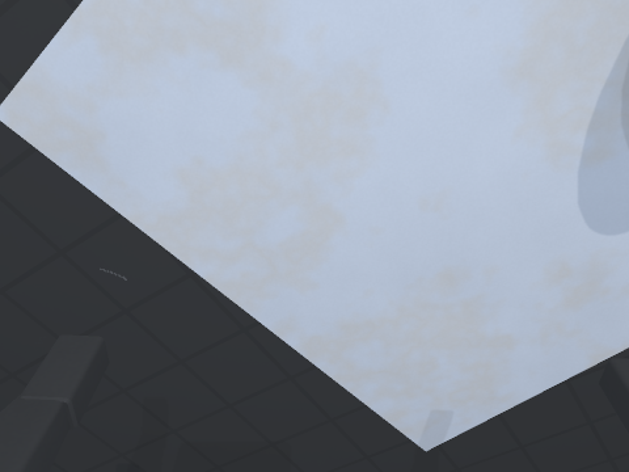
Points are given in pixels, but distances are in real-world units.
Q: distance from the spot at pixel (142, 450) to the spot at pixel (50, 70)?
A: 163 mm
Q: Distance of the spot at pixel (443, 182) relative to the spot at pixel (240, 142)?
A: 61 mm
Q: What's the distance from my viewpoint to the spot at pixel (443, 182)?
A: 157 mm
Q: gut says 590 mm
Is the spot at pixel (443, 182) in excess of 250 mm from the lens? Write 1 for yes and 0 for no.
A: 0
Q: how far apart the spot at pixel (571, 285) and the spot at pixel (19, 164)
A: 180 mm
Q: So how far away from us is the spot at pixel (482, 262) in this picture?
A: 173 mm
